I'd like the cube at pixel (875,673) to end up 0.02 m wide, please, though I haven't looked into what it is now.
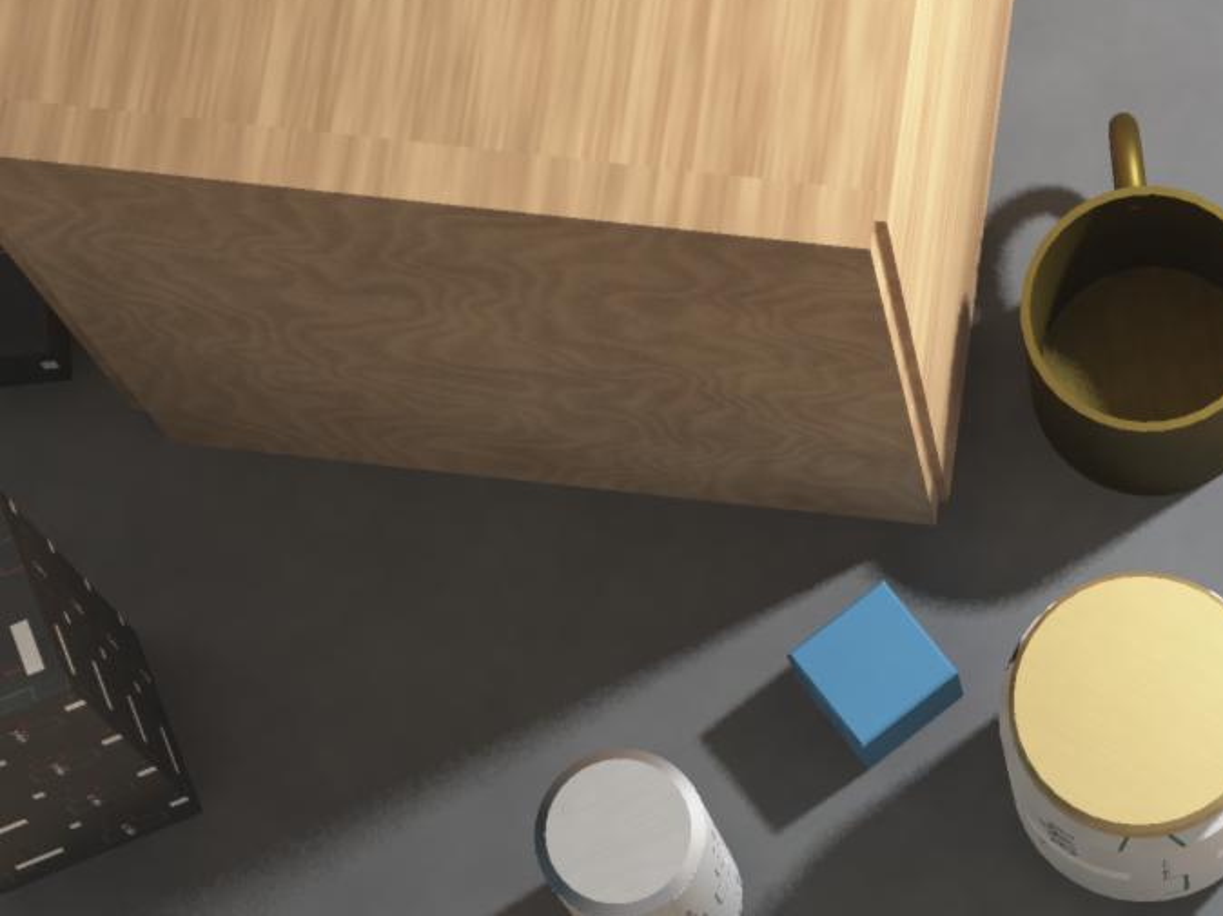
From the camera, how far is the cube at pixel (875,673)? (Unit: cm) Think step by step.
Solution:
Actual size ~ 4.2 cm
Endpoints: (826, 713), (926, 634)
Size in the image = sqrt((926 - 826)**2 + (713 - 634)**2) = 127 px
Focal length ~ 5210 px
Distance from the camera = focal length * actual size / size in the image = 5210 * 4.2 / 127 = 172.3 cm
